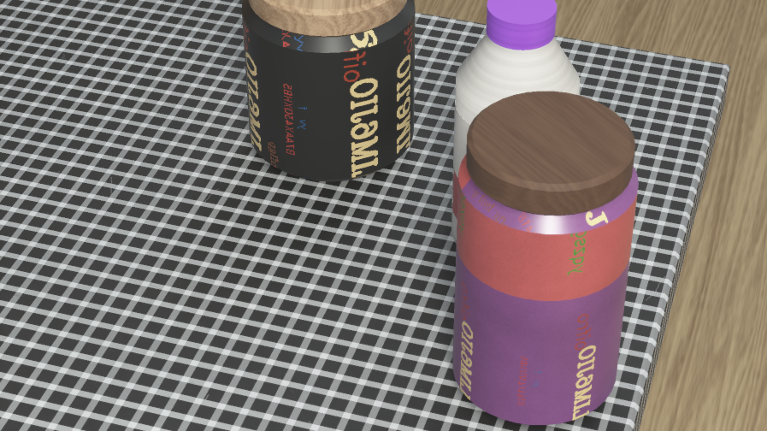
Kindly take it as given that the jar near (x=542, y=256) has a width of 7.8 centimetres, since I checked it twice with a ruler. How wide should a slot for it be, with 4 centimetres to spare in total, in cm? That would be 11.8 centimetres.
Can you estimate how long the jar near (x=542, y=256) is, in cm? Along its longest axis, the jar near (x=542, y=256) measures 15.8 centimetres.
